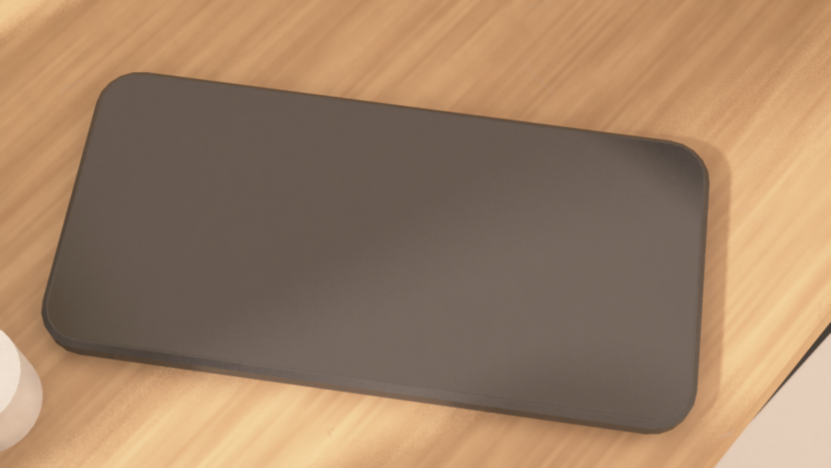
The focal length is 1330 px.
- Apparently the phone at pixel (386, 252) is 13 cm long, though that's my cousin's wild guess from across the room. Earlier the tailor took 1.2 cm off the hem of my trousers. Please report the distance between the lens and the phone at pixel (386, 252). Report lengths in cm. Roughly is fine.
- ~33 cm
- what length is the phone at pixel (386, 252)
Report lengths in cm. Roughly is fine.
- ~16 cm
